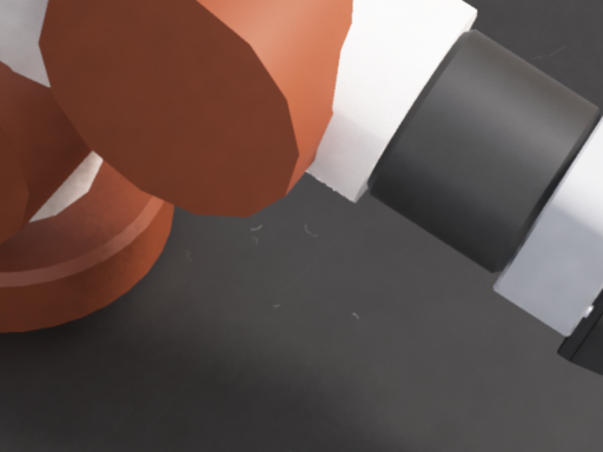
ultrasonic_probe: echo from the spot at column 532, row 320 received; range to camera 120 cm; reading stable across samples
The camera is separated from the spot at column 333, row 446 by 116 cm.
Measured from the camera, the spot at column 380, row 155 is 103 cm away.
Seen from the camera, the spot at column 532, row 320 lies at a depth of 120 cm.
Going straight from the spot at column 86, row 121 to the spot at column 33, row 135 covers 6 cm.
